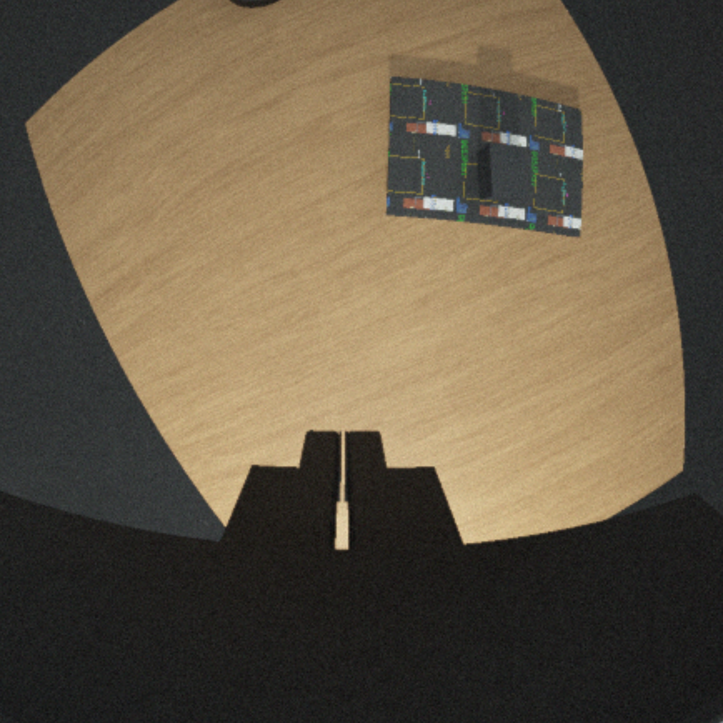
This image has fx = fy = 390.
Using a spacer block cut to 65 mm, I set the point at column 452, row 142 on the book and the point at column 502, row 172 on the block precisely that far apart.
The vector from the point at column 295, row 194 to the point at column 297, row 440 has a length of 279 mm.
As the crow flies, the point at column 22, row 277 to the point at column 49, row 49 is 905 mm.
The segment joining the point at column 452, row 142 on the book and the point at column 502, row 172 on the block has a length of 65 mm.
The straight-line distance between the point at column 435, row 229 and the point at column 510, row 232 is 83 mm.
